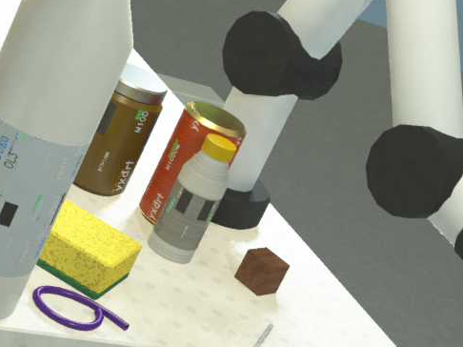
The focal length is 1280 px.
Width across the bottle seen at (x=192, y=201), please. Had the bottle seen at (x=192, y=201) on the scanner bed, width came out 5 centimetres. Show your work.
Physical size: about 5.0 cm (given)
So the width is 5.0 cm.
